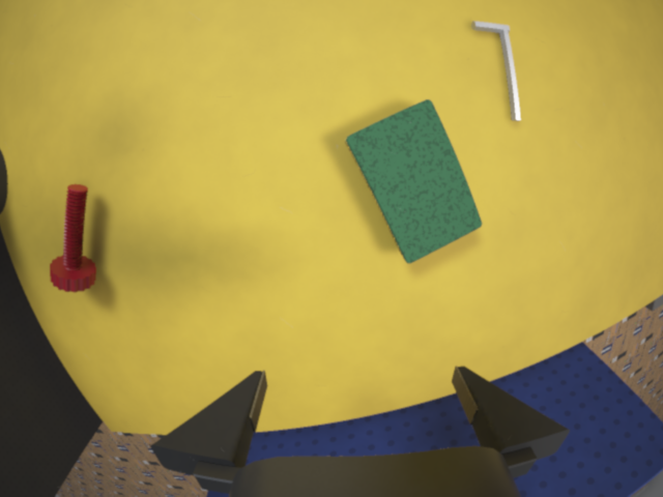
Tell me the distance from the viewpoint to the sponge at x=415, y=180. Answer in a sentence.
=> The range from the camera to the sponge at x=415, y=180 is 197 mm.
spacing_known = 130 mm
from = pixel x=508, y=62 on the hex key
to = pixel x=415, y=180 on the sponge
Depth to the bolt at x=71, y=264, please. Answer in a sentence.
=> The distance between the lens and the bolt at x=71, y=264 is 211 mm.
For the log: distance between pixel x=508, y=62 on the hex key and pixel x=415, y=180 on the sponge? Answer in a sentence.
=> The segment joining pixel x=508, y=62 on the hex key and pixel x=415, y=180 on the sponge has a length of 130 mm.
